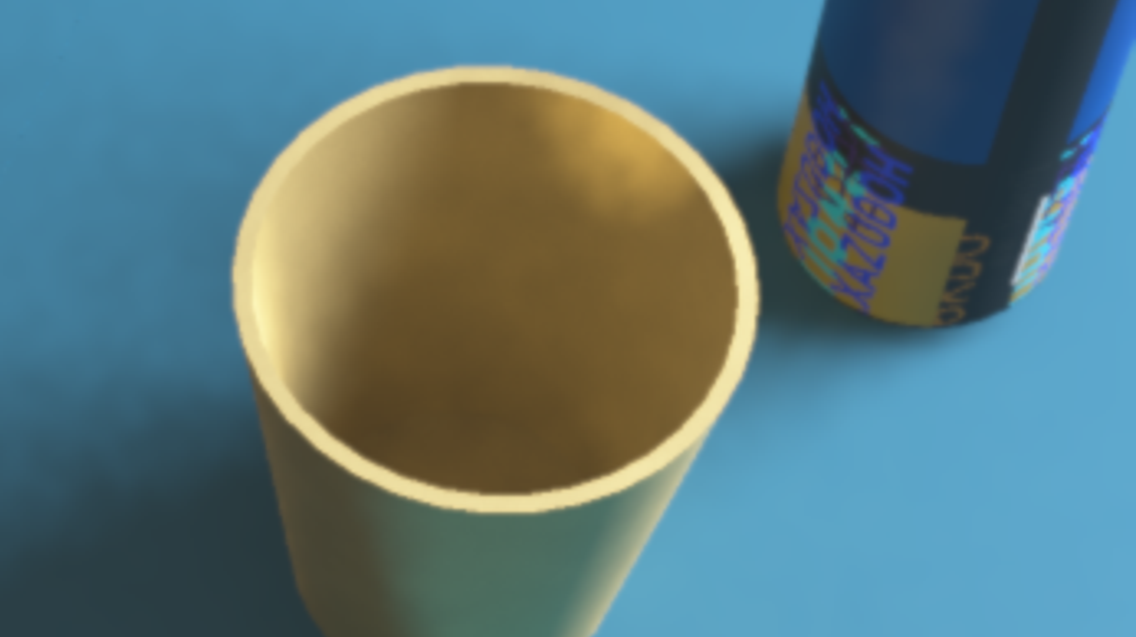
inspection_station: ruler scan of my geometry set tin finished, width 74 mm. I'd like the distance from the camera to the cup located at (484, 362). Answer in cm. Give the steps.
Physical size ≈ 8.1 cm
Edges: (240, 239), (673, 486)
Size in the image = √((673 - 240)² + (486 - 239)²) = 498 px
Focal length ≈ 4210 px
Distance from the camera = focal length × physical size / size in the image = 4210 × 8.1 / 498 = 68.5 cm
